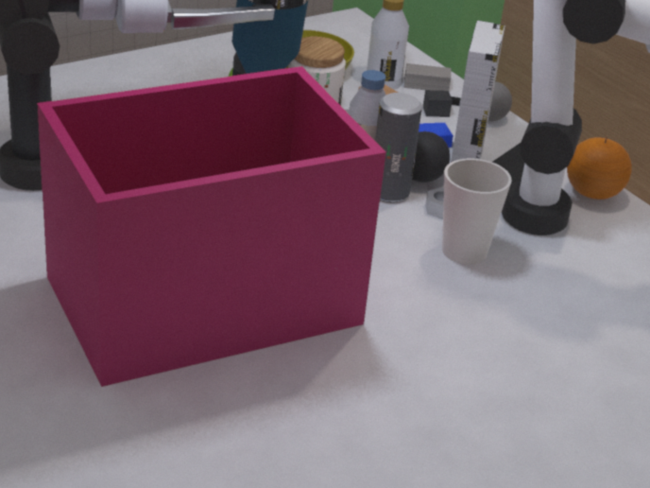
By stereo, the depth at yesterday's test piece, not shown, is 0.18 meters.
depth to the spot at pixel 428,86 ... 1.9 meters.
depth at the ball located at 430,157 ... 1.6 meters.
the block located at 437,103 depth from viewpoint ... 1.8 meters.
